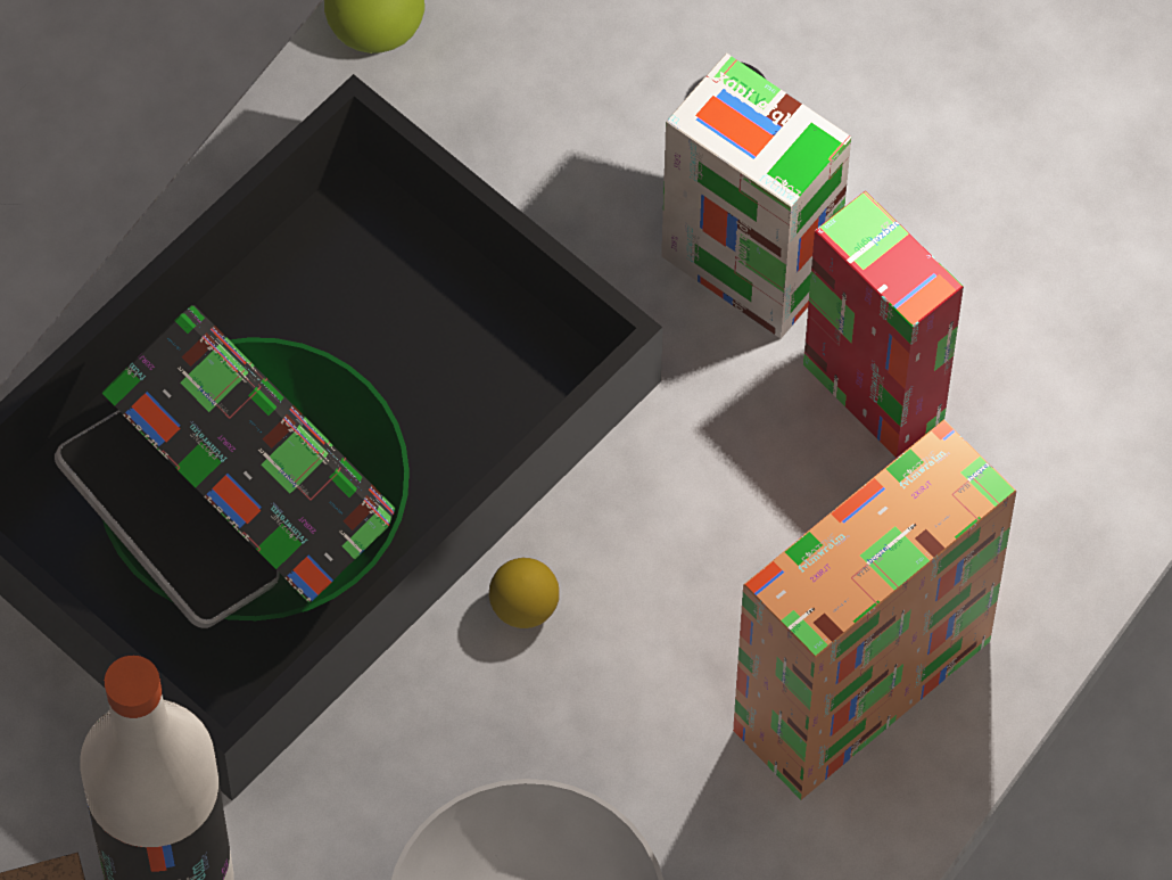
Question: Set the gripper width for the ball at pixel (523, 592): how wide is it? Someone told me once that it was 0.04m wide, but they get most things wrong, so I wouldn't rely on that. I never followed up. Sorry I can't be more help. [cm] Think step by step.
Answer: Distance: about 320.4 cm
Endpoints: (489, 593), (559, 593)
Apparent size = 559 - 489 = 70 px
Focal length: about 5330 px
Actual size = distance * apparent size / focal length = 320.4 * 70 / 5330 = 4.2 cm
